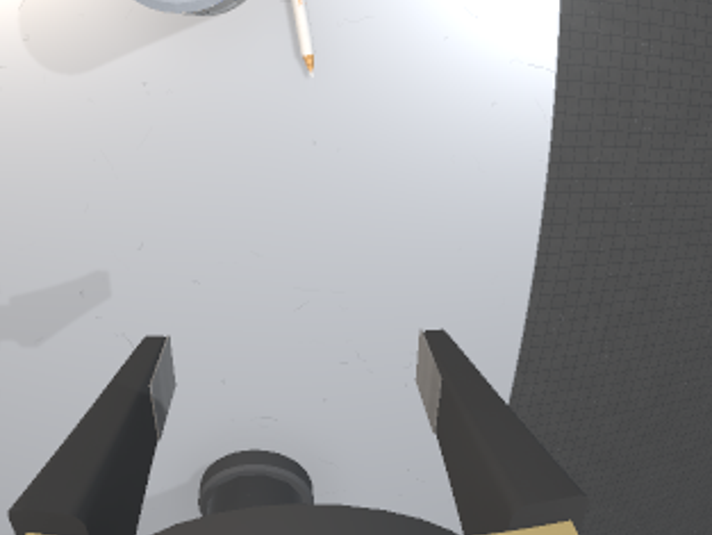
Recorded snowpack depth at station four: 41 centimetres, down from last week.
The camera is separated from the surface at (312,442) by 45.3 centimetres.
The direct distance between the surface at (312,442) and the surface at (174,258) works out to 18 centimetres.
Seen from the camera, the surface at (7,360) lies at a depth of 39.3 centimetres.
